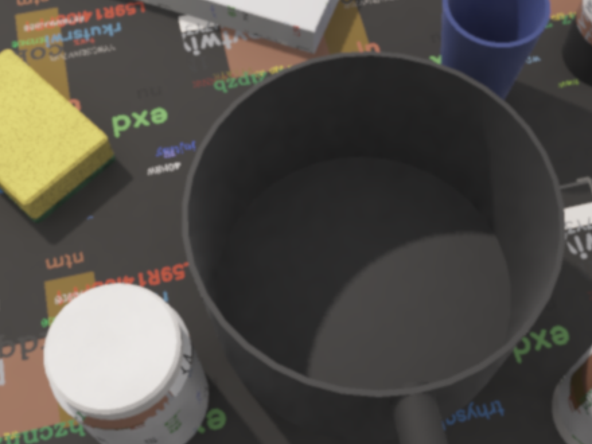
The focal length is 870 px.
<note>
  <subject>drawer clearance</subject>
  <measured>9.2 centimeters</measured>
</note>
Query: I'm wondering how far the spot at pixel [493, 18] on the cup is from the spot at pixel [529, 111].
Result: Taking depth into account, the spot at pixel [493, 18] on the cup and the spot at pixel [529, 111] are 7.3 centimeters apart.
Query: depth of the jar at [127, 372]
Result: The distance from the camera to the jar at [127, 372] is 42.6 centimeters.
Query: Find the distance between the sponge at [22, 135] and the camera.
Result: The sponge at [22, 135] sits 57.6 centimeters from the camera.
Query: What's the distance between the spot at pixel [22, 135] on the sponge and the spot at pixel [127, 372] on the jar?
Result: Taking depth into account, the spot at pixel [22, 135] on the sponge and the spot at pixel [127, 372] on the jar are 21.9 centimeters apart.
